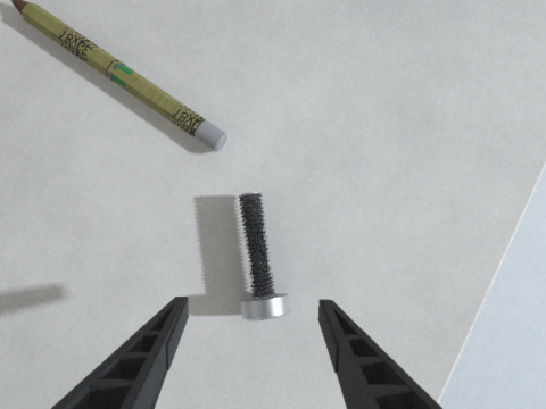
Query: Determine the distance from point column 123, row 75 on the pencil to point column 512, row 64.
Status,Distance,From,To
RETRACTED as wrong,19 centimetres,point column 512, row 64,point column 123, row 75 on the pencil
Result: 19.7 centimetres
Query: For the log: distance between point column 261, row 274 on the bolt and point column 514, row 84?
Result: 15.9 centimetres
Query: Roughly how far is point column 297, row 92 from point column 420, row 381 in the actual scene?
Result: 15.4 centimetres
